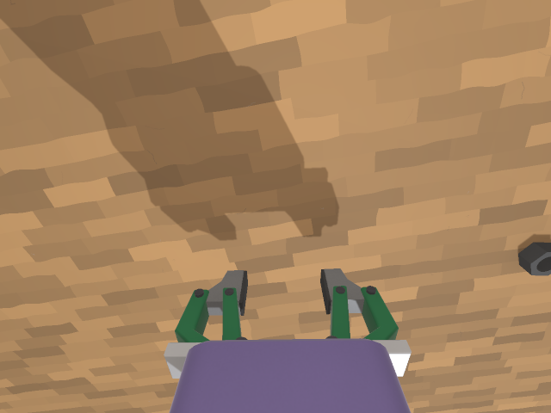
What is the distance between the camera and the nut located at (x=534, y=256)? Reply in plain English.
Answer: Seen from the camera, the nut located at (x=534, y=256) lies at a depth of 170 millimeters.
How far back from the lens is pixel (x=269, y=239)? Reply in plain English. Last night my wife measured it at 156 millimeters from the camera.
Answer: Pixel (x=269, y=239) has a depth from the camera of 156 millimeters.
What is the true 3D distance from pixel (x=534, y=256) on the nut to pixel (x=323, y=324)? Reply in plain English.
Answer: Going straight from pixel (x=534, y=256) on the nut to pixel (x=323, y=324) covers 133 millimeters.
